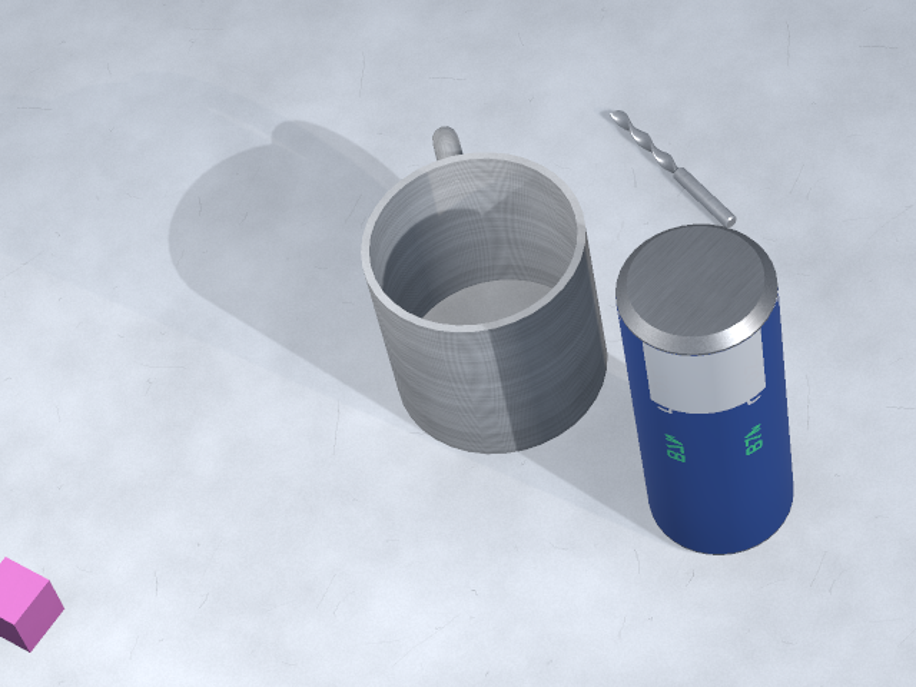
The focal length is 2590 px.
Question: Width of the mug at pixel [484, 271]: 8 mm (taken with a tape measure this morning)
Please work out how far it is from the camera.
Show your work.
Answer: 8 mm can't be right, so I'll go by the picture.
True size ≈ 8.0 cm
Endpoints: (373, 307), (592, 269)
Size in the image = √((592 − 373)² + (307 − 269)²) = 222 px
Depth = focal length × true size ÷ size in the image = 2590 × 8.0 ÷ 222 = 93.3 cm
